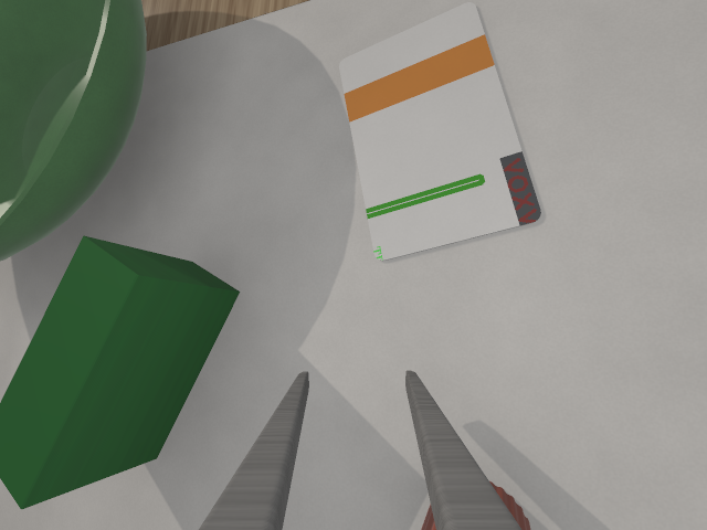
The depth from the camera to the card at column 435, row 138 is 12 cm.
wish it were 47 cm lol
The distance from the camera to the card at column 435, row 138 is 12 cm.
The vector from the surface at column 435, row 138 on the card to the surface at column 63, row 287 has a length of 13 cm.
